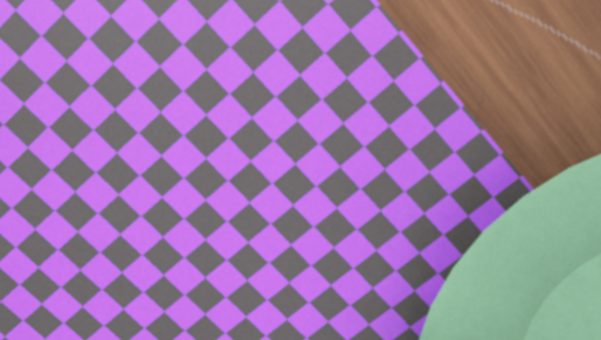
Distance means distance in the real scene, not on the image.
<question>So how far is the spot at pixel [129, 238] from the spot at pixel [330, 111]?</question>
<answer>6.5 centimeters</answer>
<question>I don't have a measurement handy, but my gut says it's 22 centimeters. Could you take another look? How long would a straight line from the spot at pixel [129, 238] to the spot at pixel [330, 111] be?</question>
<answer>6.5 centimeters</answer>
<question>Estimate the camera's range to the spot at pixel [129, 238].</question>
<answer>19.8 centimeters</answer>
